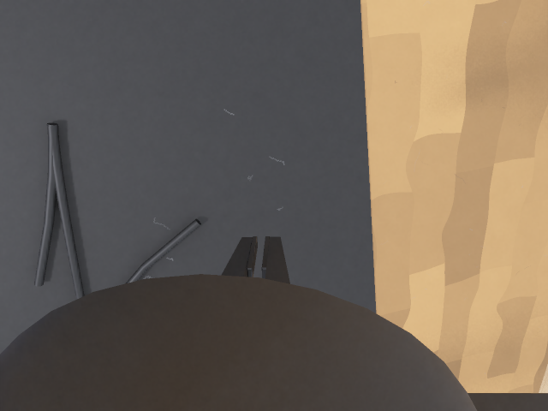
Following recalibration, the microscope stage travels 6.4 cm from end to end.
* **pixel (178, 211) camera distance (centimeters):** 21.6
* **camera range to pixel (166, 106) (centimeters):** 18.9
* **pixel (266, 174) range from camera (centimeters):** 21.7
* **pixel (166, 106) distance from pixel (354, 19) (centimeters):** 11.6
